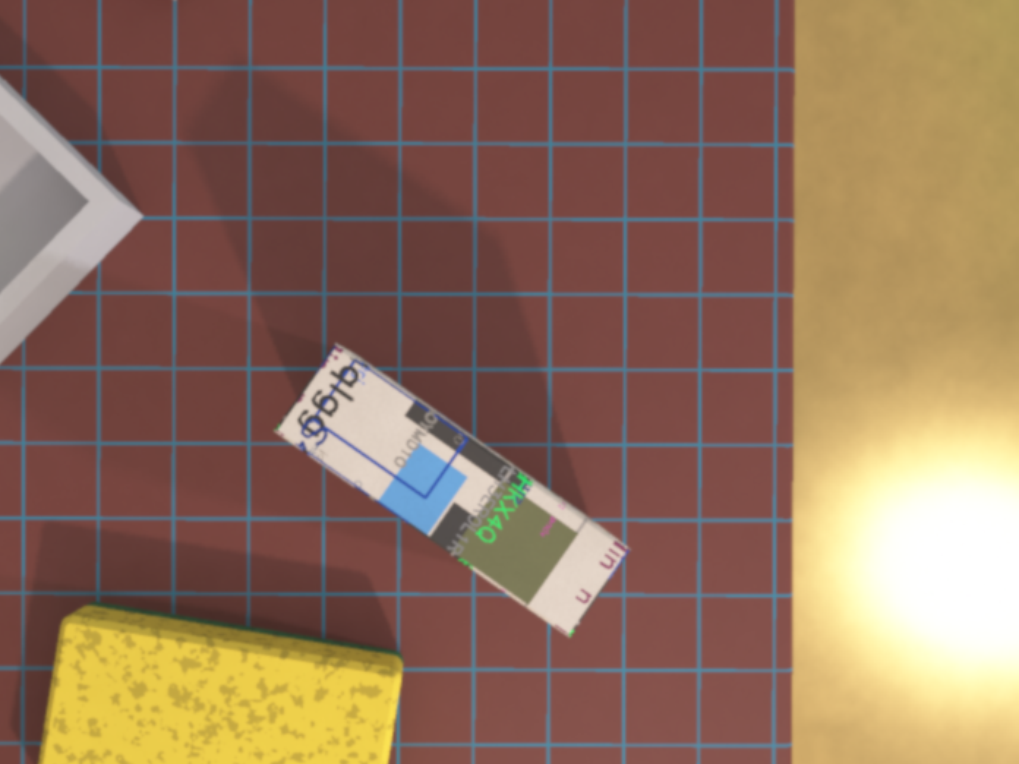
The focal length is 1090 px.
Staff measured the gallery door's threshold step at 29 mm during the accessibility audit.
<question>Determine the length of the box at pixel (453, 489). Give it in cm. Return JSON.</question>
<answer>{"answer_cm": 9.1}</answer>
